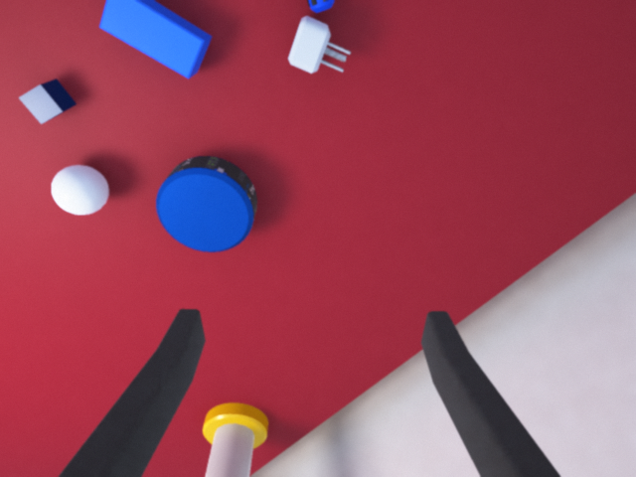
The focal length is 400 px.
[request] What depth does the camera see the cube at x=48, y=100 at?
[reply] 30.4 centimeters
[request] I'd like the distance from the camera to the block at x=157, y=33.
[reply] 27.5 centimeters
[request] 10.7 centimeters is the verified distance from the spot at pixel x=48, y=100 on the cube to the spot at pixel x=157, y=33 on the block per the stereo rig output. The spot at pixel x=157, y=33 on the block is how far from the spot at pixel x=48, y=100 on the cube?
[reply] 10.7 centimeters
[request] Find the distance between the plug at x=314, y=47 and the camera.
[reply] 27.2 centimeters
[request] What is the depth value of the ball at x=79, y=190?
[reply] 32.8 centimeters
